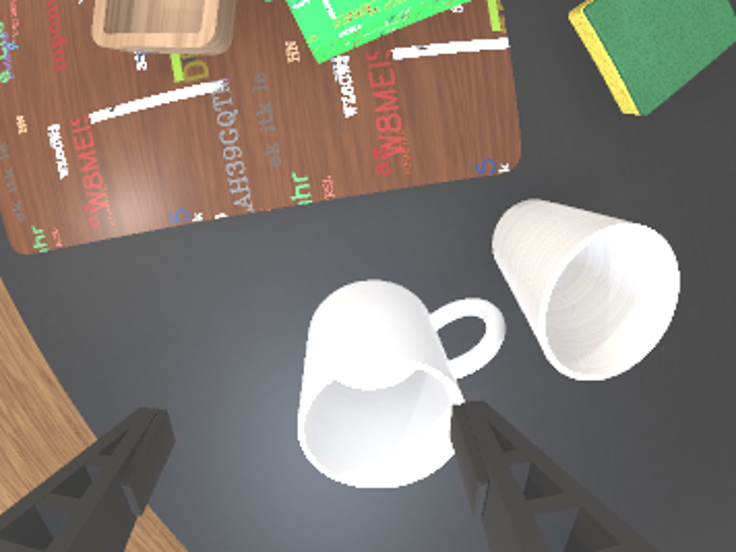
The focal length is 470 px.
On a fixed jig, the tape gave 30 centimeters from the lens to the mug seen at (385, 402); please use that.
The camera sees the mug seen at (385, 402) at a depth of 30 centimeters.
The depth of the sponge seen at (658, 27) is 21.9 centimeters.
